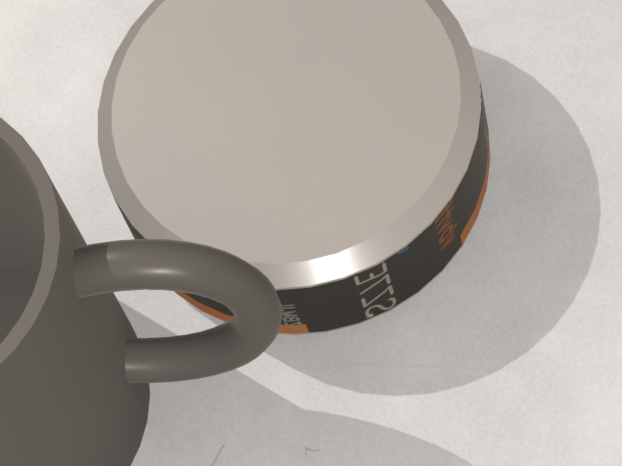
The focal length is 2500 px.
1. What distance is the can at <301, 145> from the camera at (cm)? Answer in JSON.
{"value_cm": 53.8}
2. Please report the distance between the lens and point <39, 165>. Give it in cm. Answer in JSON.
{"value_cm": 48.5}
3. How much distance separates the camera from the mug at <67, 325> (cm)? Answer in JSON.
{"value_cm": 48.8}
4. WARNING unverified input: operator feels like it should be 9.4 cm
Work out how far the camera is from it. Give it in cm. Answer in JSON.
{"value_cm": 48.8}
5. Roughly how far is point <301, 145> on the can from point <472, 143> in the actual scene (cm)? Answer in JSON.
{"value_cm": 3.7}
